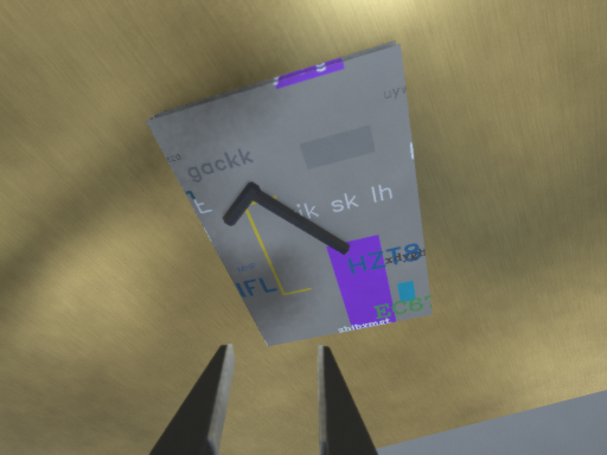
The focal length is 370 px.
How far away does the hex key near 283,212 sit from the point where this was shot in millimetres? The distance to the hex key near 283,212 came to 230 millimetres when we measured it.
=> 230 millimetres.
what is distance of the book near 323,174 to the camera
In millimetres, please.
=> 224 millimetres.
